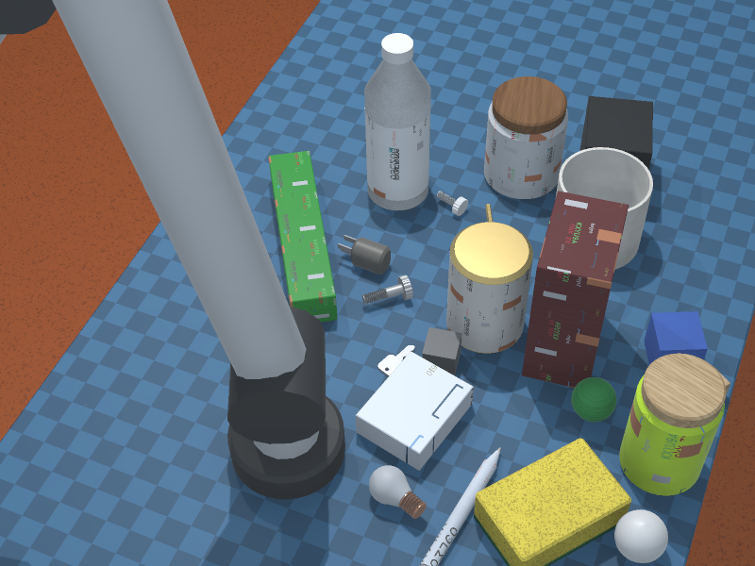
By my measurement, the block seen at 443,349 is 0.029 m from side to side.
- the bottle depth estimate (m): 0.963
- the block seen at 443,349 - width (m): 0.029
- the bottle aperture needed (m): 0.054
